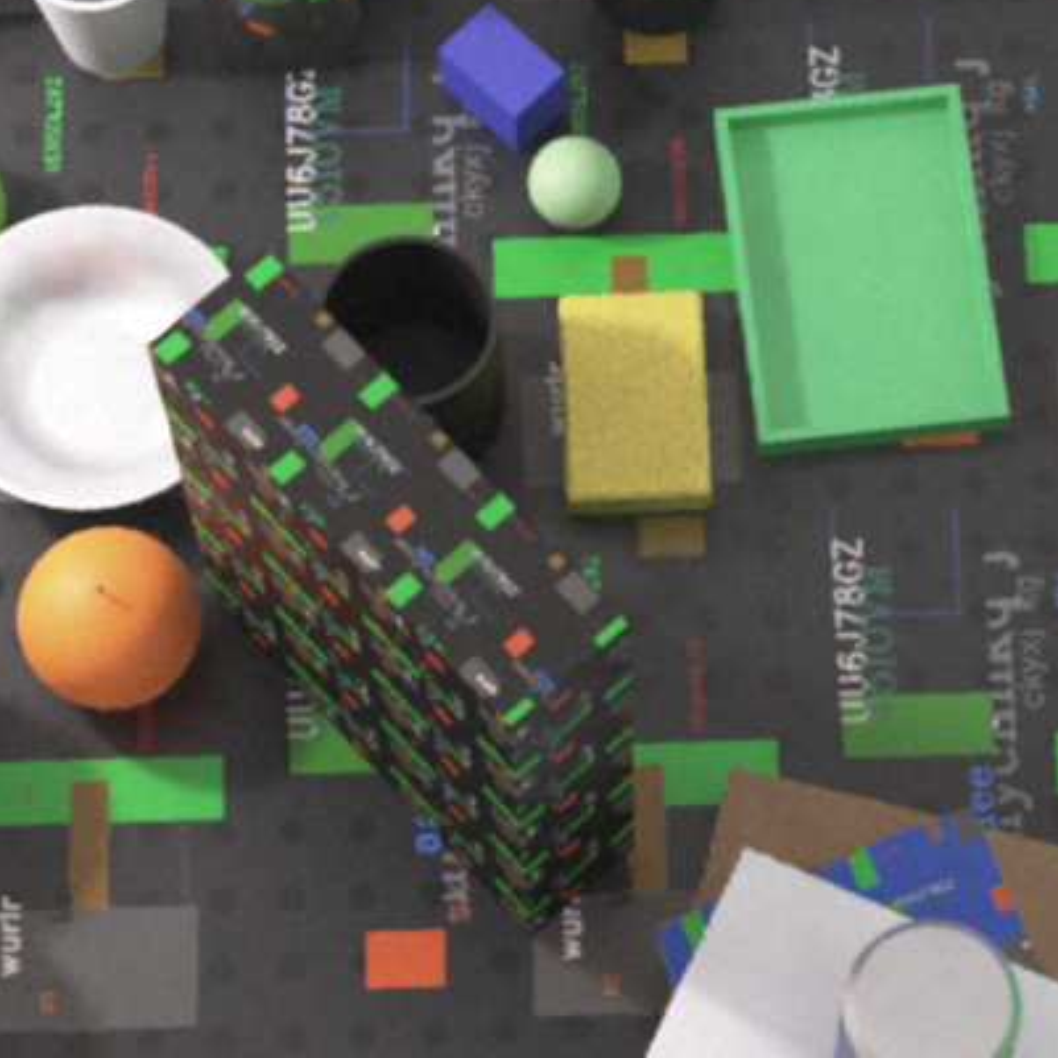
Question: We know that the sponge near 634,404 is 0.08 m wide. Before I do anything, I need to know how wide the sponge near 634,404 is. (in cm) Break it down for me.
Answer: Actual span: about 8.0 cm (your figure)
Answer: 8.0 cm
